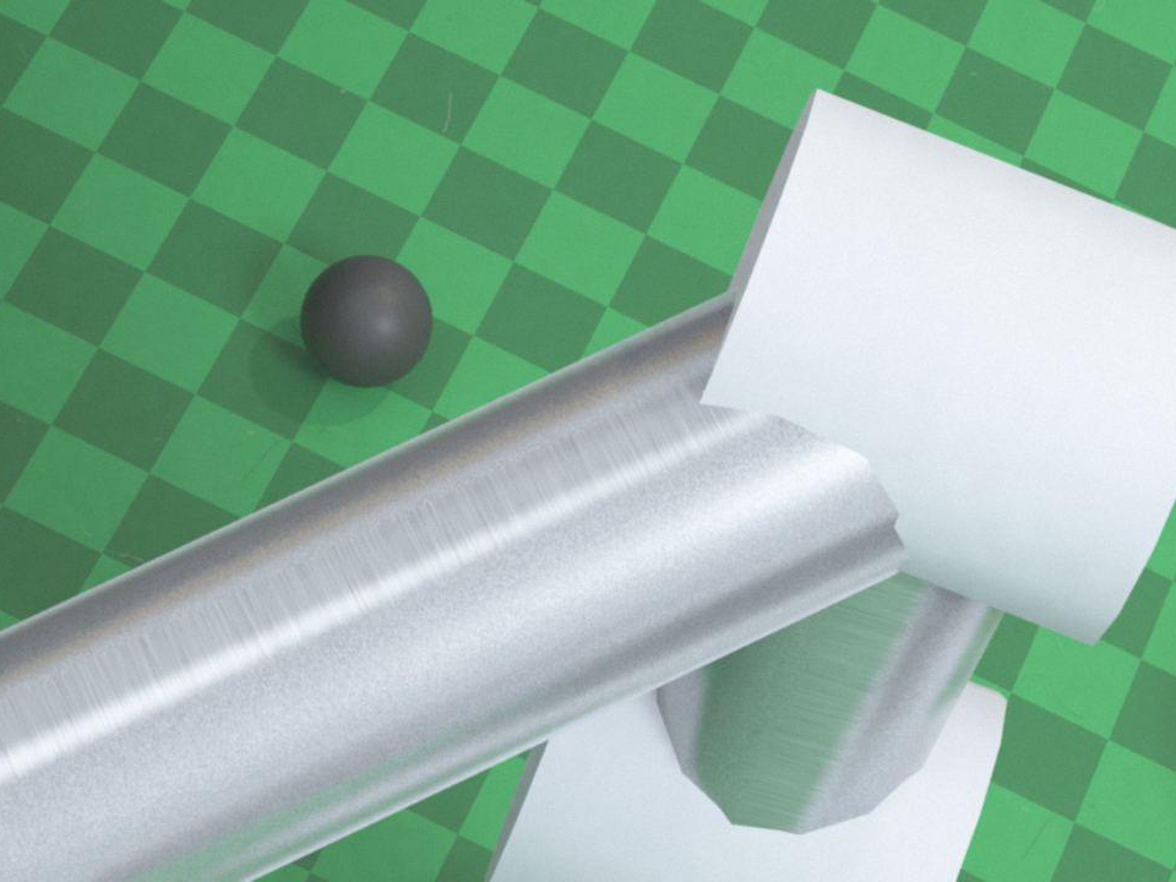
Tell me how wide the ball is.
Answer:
about 0.03 m
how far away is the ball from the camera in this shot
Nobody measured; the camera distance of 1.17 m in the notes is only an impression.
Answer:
about 1.22 m
